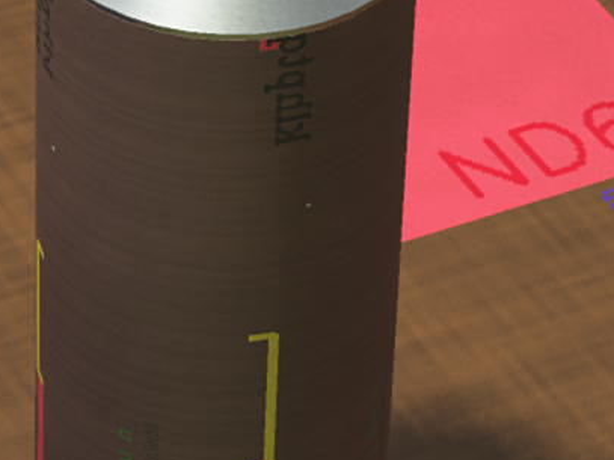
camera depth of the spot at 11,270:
802 millimeters
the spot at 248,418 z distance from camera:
679 millimeters
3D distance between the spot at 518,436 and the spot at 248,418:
104 millimeters
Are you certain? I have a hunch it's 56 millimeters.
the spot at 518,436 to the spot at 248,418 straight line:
104 millimeters
